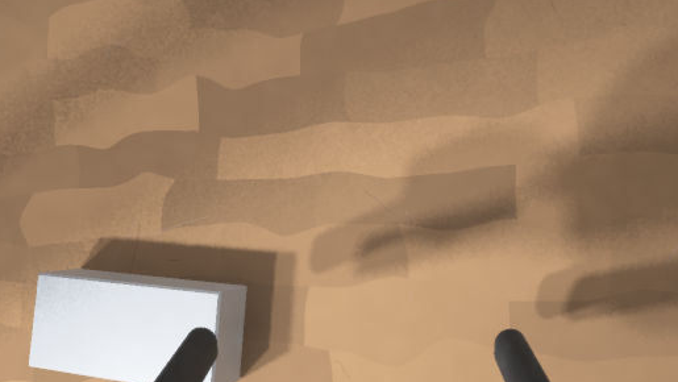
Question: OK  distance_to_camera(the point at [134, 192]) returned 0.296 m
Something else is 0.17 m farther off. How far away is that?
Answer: That comes to 0.466 m.

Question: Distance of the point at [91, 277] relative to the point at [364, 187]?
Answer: 0.158 m

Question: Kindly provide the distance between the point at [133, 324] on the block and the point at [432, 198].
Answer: 0.17 m

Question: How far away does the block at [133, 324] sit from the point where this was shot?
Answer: That's 0.254 m.

